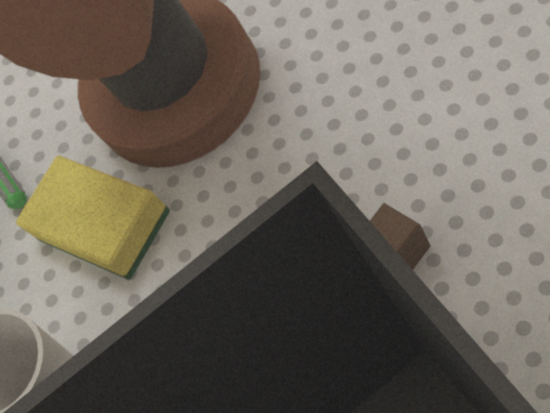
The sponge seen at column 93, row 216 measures 6 cm across.
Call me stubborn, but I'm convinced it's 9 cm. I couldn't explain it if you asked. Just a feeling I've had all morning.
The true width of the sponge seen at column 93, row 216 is 6 cm.
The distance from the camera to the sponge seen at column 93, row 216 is 63 cm.
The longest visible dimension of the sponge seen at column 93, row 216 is 9 cm.
